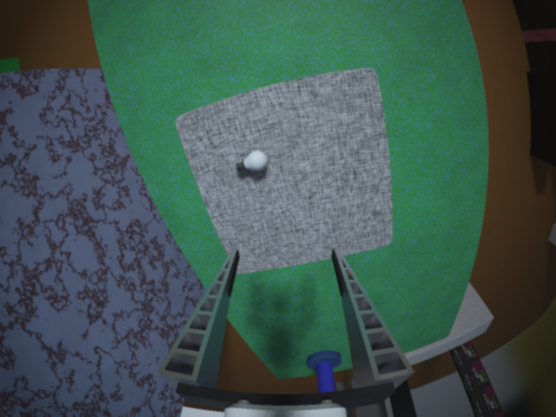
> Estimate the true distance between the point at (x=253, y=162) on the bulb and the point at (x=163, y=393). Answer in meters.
Looks like 0.748 m.
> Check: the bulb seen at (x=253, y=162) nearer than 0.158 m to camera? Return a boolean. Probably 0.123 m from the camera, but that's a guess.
False
